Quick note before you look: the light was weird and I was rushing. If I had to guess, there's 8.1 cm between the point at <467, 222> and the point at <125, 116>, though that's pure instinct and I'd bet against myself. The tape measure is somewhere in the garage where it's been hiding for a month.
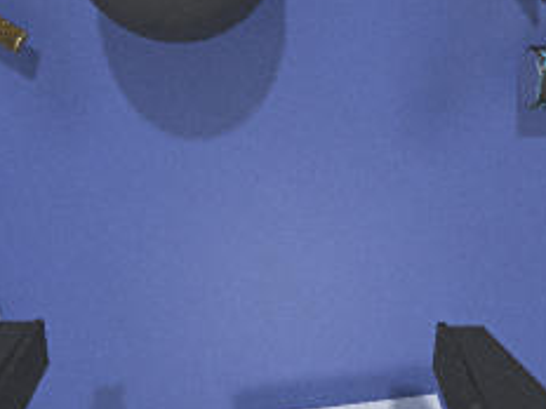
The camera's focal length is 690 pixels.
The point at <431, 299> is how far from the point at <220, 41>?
Approx. 8.7 cm
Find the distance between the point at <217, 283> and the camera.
Approx. 18.4 cm
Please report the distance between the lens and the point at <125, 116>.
Approx. 16.9 cm
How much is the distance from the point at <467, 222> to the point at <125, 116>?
Approx. 9 cm
